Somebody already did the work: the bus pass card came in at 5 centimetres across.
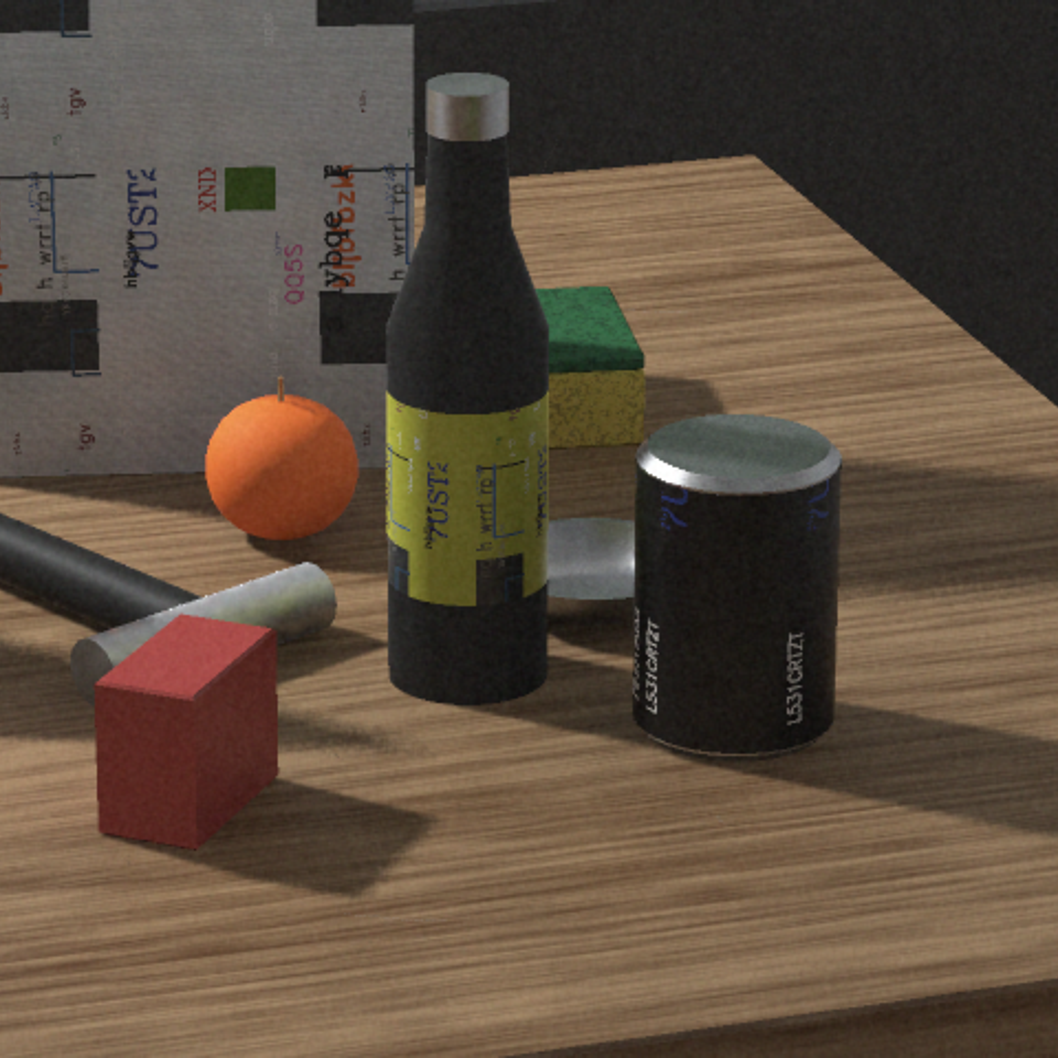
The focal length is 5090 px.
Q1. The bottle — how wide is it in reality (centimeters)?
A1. Looks like 6 centimeters.

